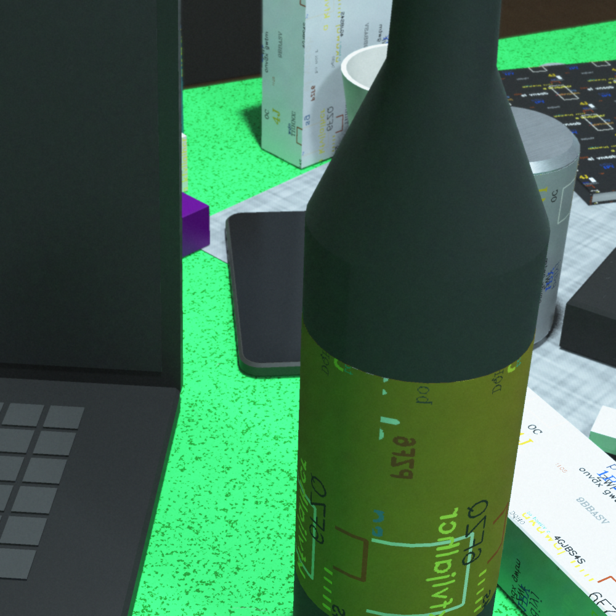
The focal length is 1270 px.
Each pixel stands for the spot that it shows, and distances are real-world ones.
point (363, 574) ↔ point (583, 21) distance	256.7 centimeters
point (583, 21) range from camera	282.1 centimeters
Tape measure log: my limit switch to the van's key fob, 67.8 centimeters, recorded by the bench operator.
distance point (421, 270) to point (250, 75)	220 centimeters
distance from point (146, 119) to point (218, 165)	28.3 centimeters
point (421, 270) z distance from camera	36.4 centimeters
